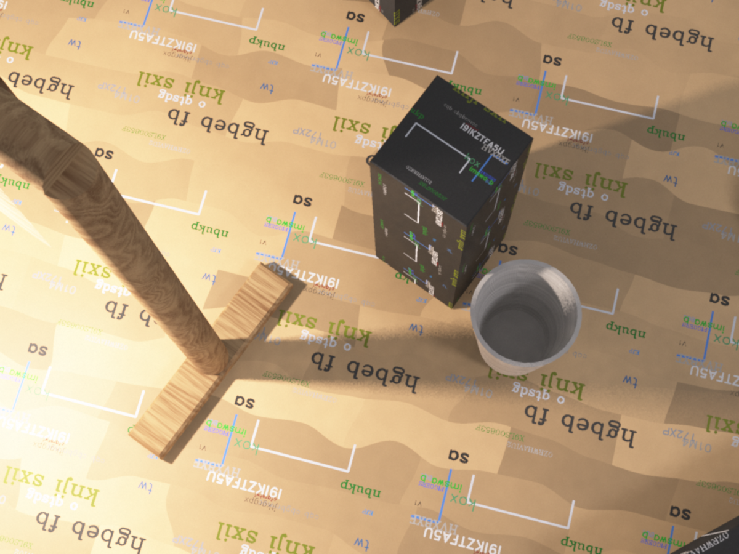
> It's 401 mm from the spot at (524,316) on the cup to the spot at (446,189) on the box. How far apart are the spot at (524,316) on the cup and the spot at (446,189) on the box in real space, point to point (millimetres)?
401 mm.
